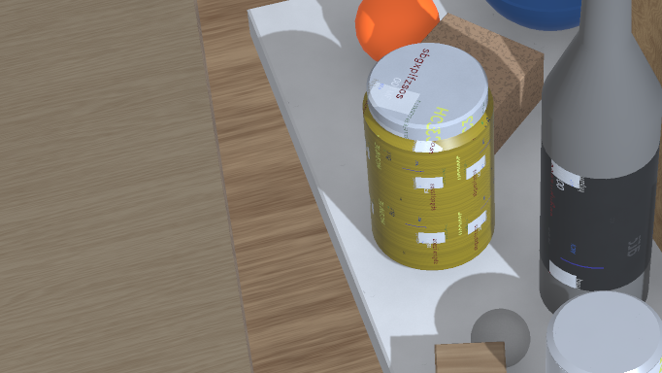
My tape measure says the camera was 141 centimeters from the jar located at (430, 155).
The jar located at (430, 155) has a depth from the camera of 141 centimeters.
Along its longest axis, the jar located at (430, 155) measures 16 centimeters.
